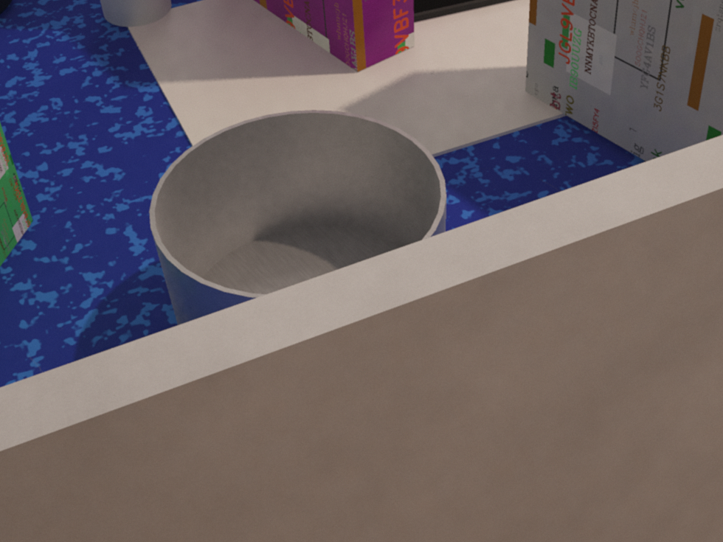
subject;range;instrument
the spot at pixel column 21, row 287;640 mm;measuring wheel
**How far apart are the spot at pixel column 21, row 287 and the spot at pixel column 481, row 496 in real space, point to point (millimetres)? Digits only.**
402

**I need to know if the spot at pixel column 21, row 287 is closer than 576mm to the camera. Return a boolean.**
False

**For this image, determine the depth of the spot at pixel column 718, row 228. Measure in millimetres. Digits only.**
281

